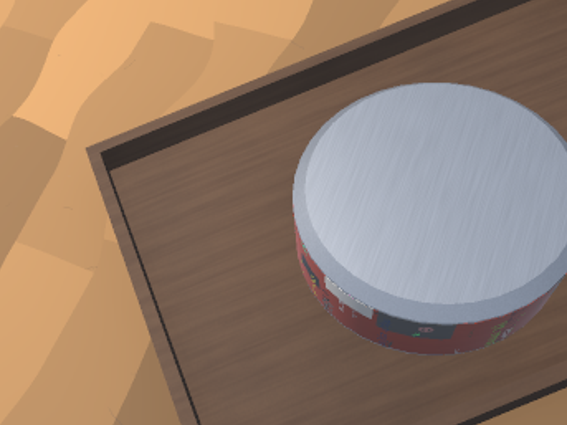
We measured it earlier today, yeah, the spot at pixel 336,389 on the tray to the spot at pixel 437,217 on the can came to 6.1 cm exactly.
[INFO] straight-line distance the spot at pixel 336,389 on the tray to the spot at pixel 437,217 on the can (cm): 6.1
